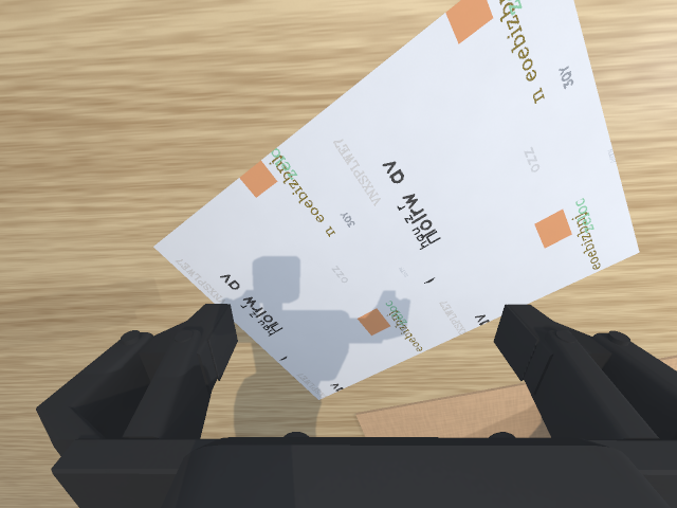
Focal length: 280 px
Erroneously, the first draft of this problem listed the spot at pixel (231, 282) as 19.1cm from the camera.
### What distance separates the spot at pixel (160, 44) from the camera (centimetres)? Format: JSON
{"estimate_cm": 15.7}

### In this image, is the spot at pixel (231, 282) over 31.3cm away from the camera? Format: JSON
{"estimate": false}

